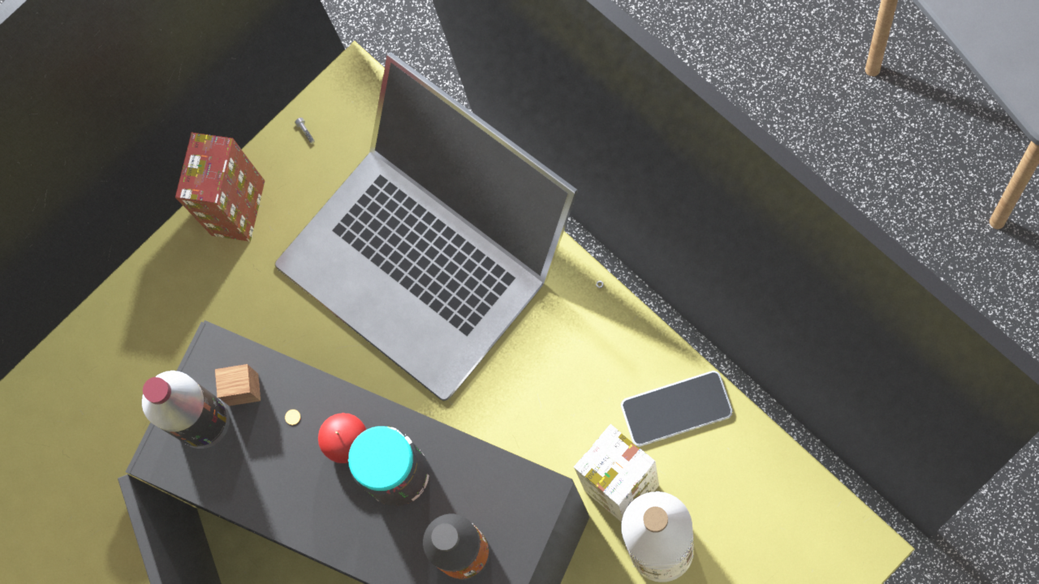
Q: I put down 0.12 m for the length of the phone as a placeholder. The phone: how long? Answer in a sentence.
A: The longest visible dimension of the phone is 0.14 m.
